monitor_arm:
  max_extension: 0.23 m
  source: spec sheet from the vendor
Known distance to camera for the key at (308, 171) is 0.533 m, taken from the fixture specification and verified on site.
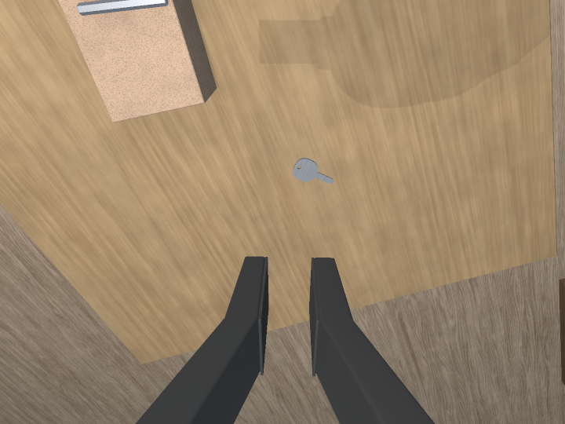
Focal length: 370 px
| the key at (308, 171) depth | 0.533 m |
